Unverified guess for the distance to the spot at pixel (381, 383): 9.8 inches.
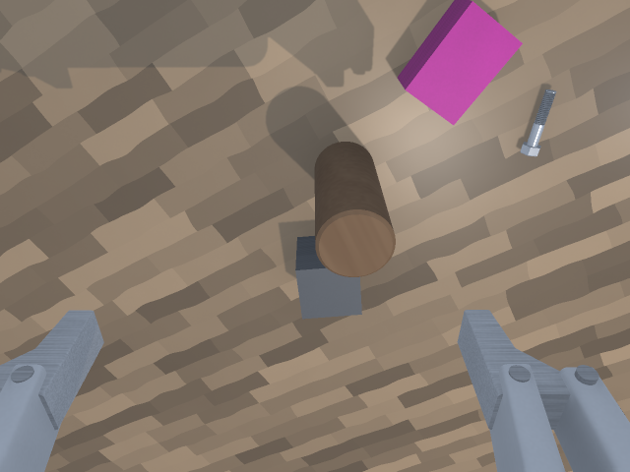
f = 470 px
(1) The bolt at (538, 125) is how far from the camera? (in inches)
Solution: 8.5
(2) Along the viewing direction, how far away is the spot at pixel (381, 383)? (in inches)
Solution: 12.3
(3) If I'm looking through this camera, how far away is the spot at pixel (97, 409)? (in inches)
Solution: 12.8
